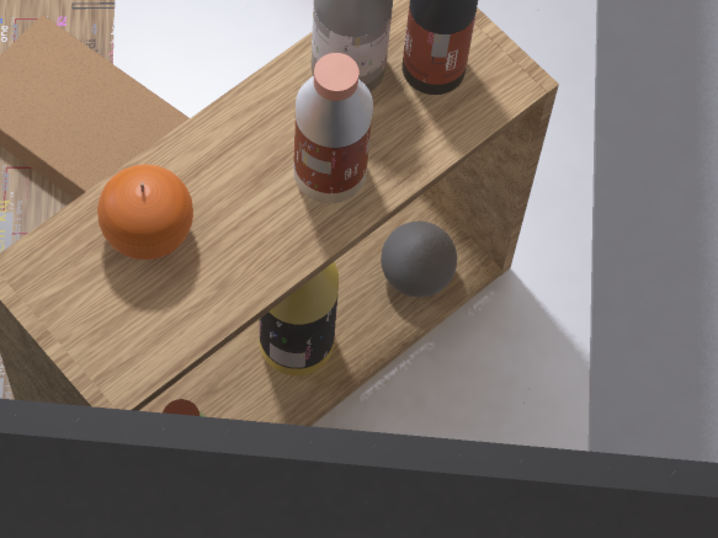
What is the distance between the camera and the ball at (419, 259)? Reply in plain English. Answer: Approximately 5.3 ft.
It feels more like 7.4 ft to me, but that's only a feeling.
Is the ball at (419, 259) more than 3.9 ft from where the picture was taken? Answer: Yes.
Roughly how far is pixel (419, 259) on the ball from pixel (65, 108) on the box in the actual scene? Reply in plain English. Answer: Around 1.2 ft, point to point.
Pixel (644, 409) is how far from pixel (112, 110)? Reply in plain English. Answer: I'd say 3 ft.
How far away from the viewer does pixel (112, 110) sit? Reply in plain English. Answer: The camera is 5.6 ft from pixel (112, 110).
